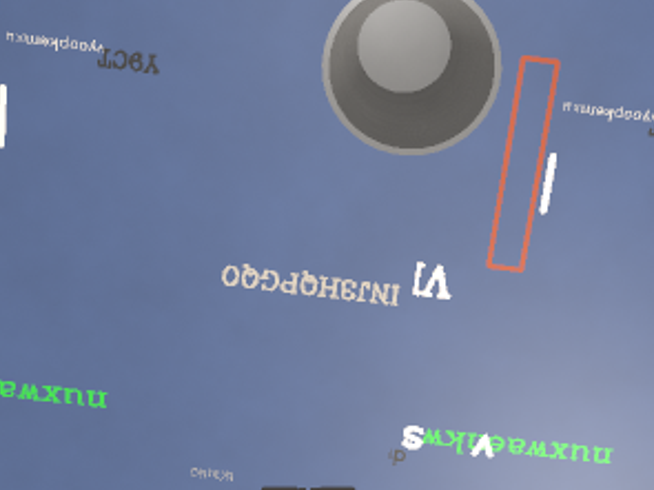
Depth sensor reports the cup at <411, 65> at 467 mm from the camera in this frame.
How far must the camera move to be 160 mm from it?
307 mm
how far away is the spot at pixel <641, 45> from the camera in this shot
462 mm
